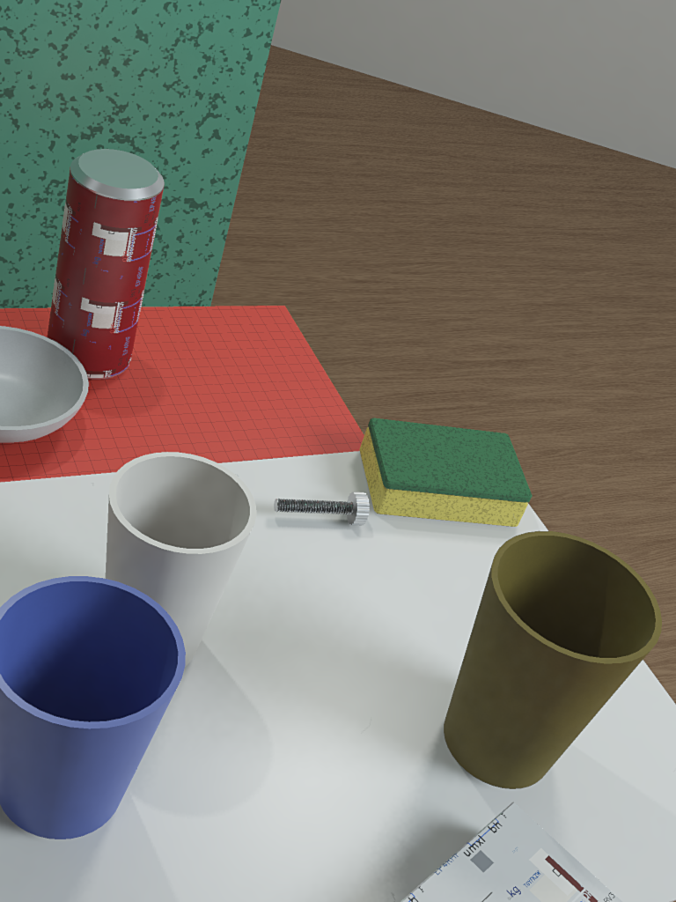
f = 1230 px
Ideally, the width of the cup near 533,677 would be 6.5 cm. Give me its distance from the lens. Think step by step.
Physical size ≈ 7.1 cm
Edge pixels: (478, 609), (598, 711)
Size in pixels = sqrt((598 - 478)^2 + (711 - 609)^2) = 157 px
Distance = focal length * physical size / size in pixels = 1230 * 7.1 / 157 = 55.6 cm
